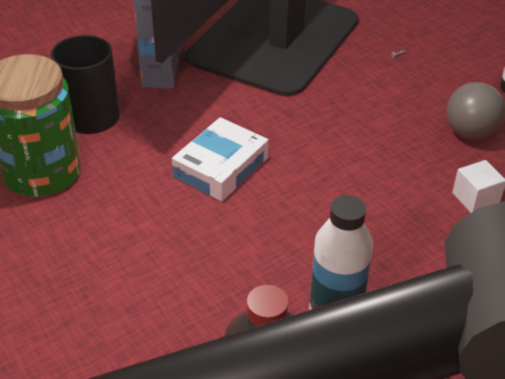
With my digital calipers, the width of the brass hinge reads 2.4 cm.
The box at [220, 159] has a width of 9.2 cm.
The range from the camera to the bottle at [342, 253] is 71.2 cm.
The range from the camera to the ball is 94.2 cm.
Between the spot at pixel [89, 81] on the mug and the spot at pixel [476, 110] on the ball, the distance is 43.4 cm.
